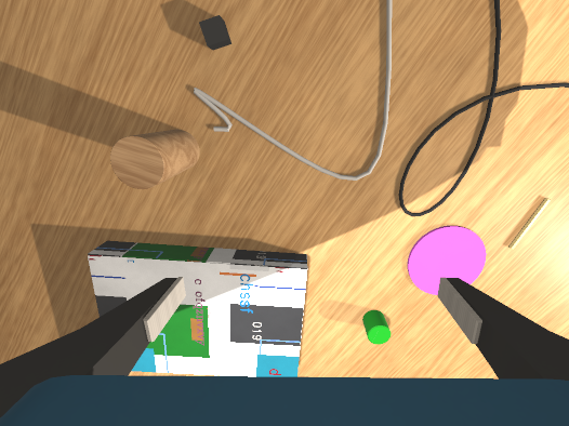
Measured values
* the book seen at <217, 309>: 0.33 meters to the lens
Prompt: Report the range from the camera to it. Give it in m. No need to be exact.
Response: 0.33 meters

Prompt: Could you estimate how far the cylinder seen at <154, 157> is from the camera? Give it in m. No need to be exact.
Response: 0.23 meters

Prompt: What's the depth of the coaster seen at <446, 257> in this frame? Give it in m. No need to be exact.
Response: 0.33 meters

